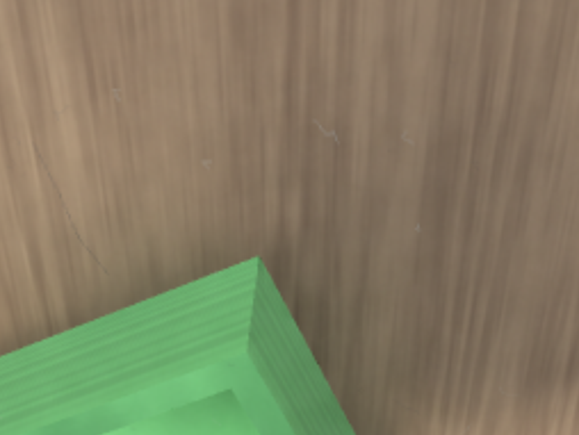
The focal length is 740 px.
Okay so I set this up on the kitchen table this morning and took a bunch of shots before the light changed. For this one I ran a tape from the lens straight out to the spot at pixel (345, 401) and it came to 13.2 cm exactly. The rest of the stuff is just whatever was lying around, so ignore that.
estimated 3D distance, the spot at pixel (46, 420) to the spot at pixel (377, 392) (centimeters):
5.7
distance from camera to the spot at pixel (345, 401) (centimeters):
13.2
